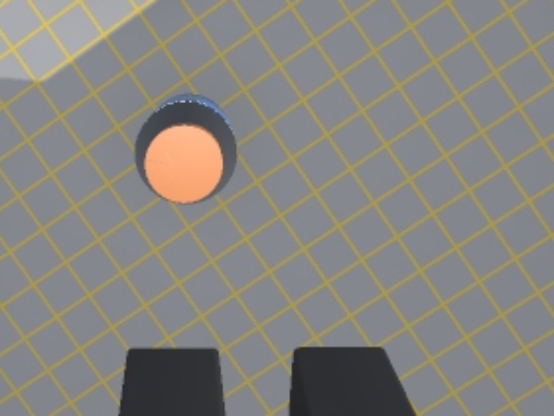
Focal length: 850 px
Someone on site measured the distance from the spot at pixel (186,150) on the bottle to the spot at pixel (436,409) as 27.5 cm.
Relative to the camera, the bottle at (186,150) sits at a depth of 38.2 cm.
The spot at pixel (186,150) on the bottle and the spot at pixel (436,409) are 27.5 cm apart.
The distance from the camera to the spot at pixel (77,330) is 53.6 cm.
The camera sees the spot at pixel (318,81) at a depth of 52.1 cm.
